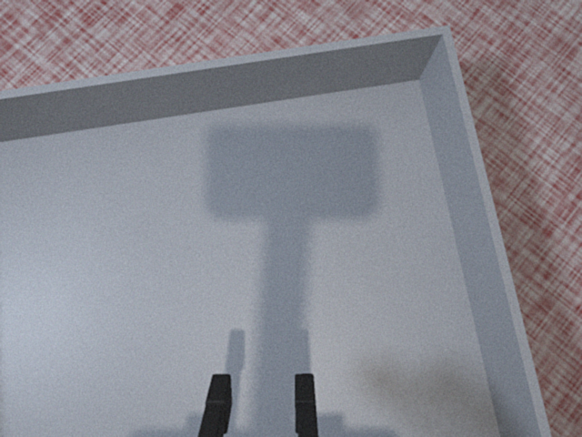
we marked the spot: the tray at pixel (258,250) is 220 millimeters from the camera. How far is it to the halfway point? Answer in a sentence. Going by the figure you gave, it's 110 millimeters.
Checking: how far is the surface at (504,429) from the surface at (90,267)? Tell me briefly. Straight line: 193 millimeters.
